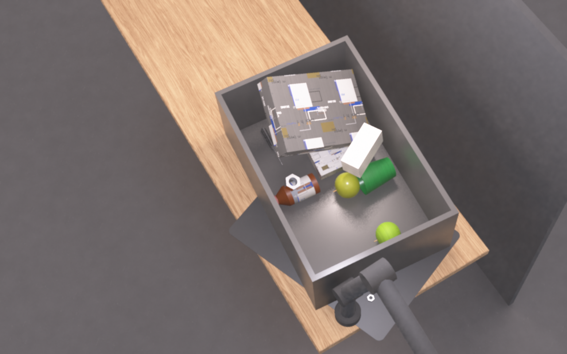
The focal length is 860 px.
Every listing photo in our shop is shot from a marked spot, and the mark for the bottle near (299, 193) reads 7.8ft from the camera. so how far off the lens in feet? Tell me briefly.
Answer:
It's 7.8ft.
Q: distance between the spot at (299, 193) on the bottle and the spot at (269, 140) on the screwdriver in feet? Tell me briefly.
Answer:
It comes to 0.7ft.
